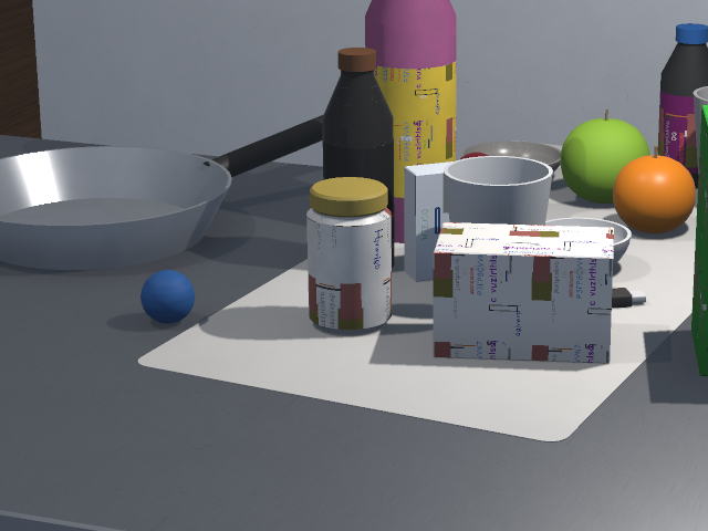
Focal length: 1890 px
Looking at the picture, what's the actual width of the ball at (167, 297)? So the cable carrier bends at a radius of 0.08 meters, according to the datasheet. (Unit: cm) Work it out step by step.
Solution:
Depth ≈ 138.9 cm
Edges: (141, 297), (194, 297)
Size in the image = 194 - 141 = 53 px
True size = depth · size in the image / focal length = 138.9 · 53 / 1890 = 3.9 cm
